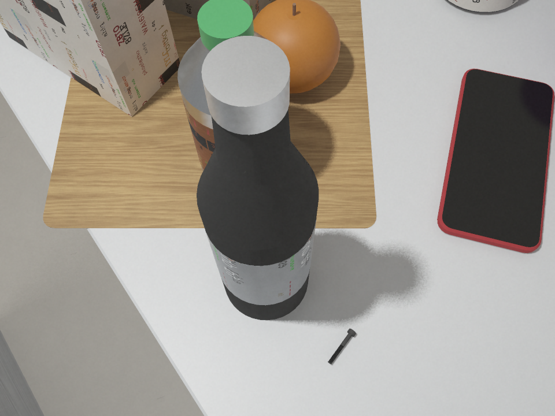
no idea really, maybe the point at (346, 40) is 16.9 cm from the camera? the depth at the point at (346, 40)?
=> 48.9 cm
